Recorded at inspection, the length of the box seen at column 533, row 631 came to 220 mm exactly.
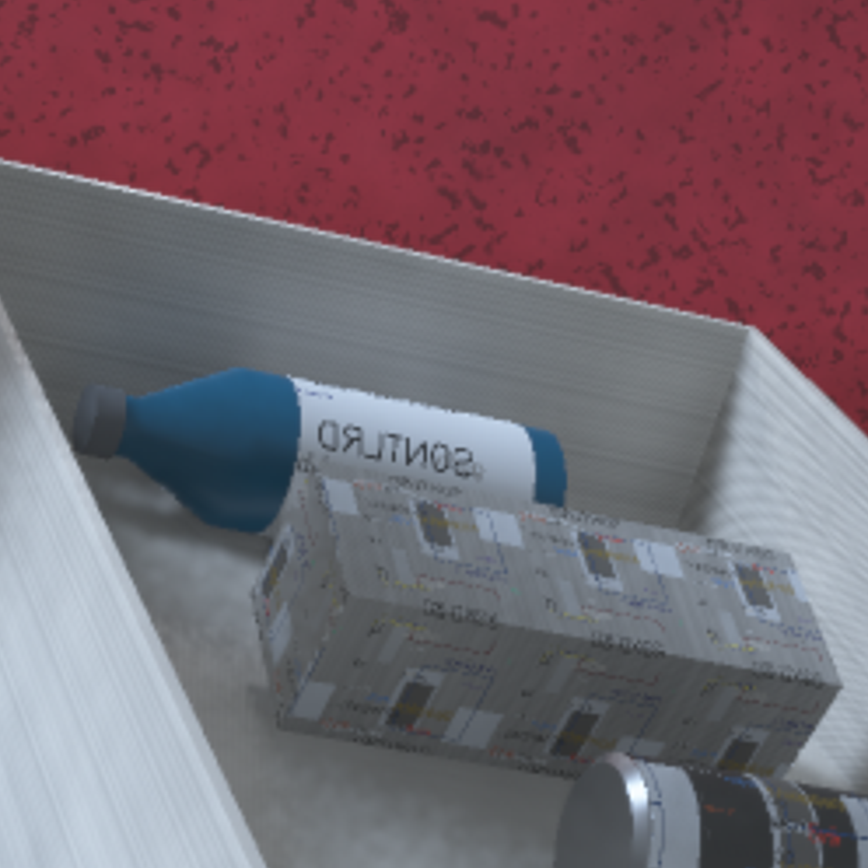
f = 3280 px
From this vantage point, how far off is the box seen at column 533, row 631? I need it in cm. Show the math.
Actual size = 22.0 cm (from the question)
Edges: (255, 585), (832, 700)
Apparent size = √((832 - 255)² + (700 - 585)²) = 588 px
Distance from the camera = focal length · actual size / apparent size = 3280 · 22.0 / 588 = 122.7 cm
